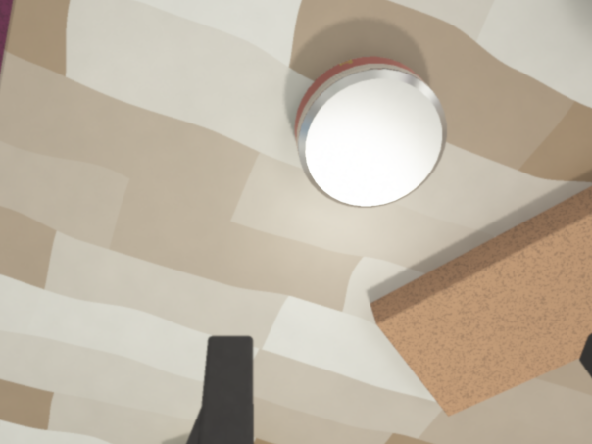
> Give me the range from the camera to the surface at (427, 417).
~0.5 metres
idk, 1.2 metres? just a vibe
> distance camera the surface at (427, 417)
~0.5 metres
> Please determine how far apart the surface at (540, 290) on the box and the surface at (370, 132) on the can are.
~0.18 metres
